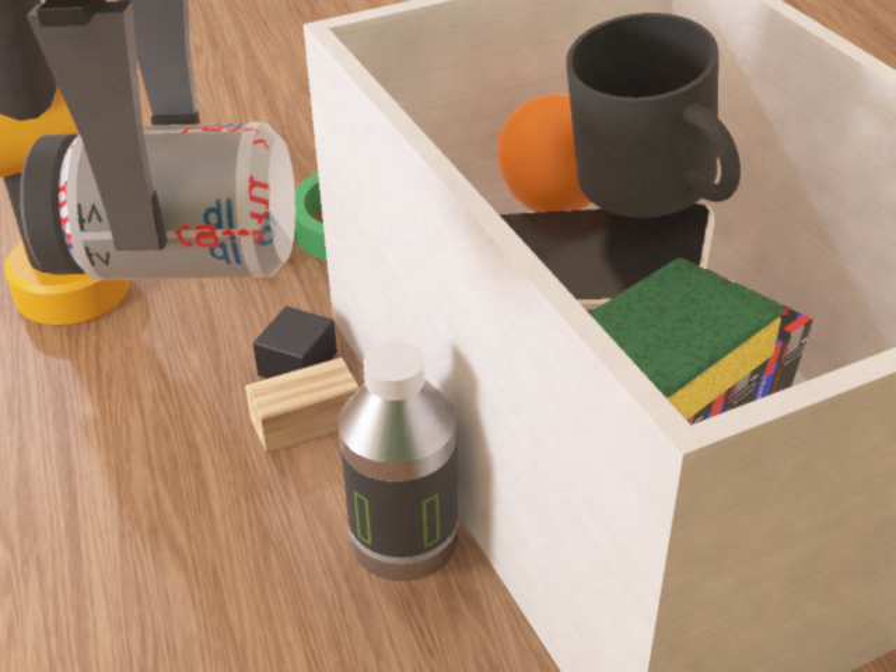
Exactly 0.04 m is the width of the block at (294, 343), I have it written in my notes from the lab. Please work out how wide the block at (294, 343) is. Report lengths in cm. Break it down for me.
Physical size ≈ 4.0 cm (given)
There's nothing to calculate: the width is 4.0 cm.
